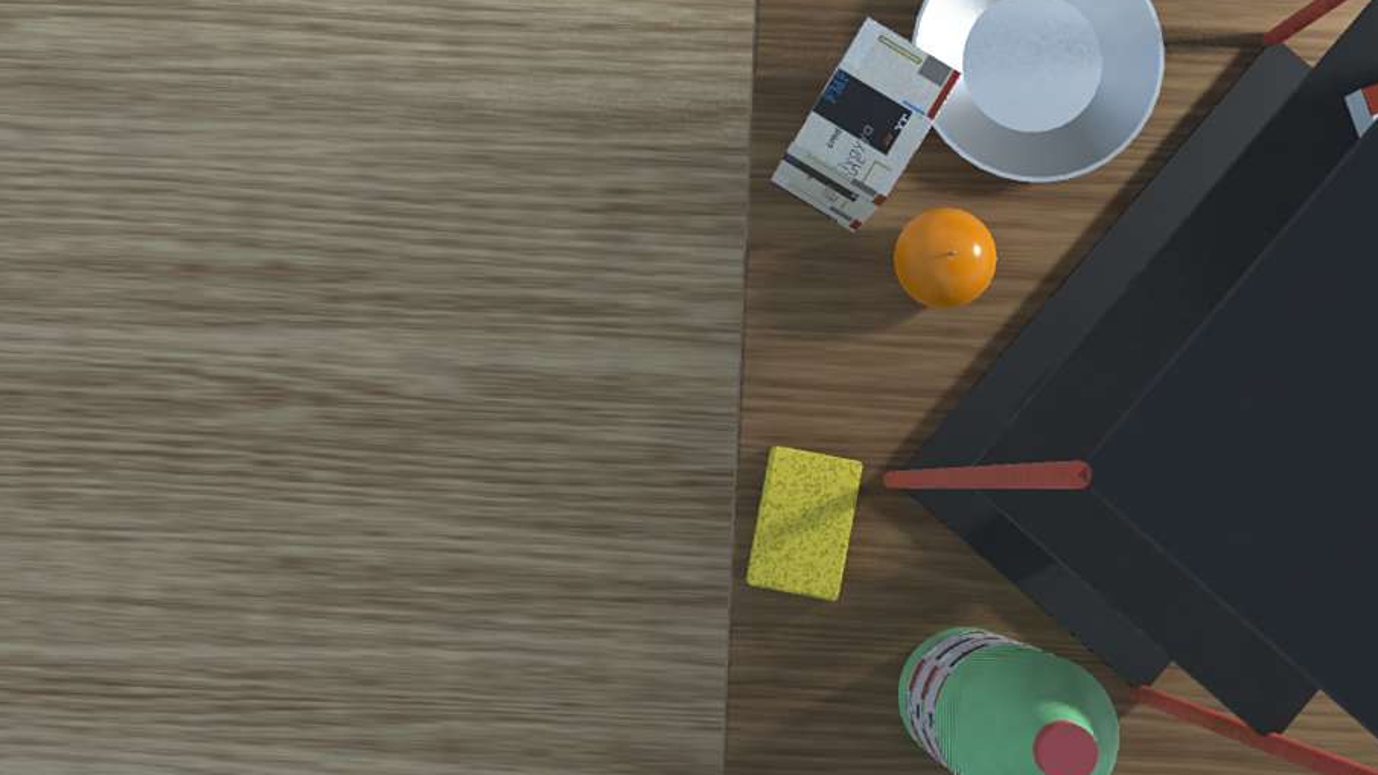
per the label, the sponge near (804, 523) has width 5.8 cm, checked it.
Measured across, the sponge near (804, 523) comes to 5.8 cm.
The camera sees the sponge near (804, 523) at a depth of 140.5 cm.
